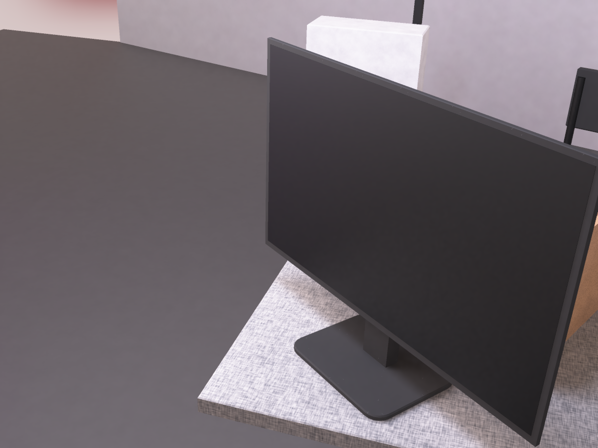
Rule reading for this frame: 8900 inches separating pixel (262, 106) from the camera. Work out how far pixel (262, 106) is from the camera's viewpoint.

8900 inches can't be right. It looks like about 186.6 inches.

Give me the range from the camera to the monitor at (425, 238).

36.7 inches

